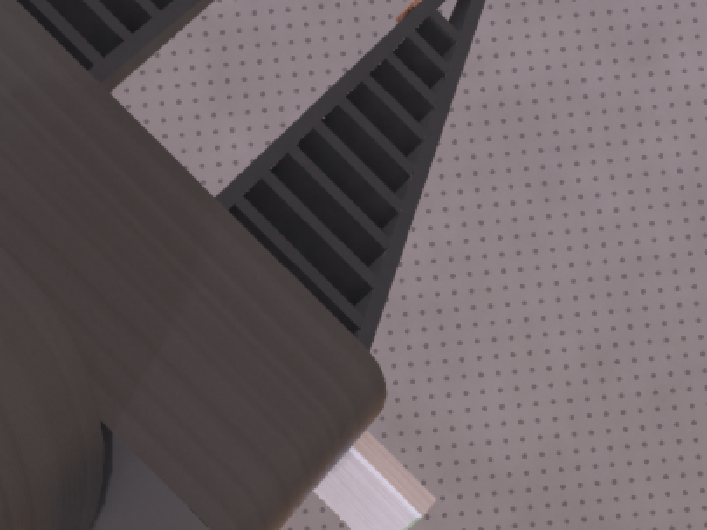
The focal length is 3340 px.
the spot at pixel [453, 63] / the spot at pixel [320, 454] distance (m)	0.11
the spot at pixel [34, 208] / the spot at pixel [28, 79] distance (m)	0.02
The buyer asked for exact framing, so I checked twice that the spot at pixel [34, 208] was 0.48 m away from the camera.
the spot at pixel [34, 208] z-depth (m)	0.48
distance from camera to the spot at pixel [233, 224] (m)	0.5
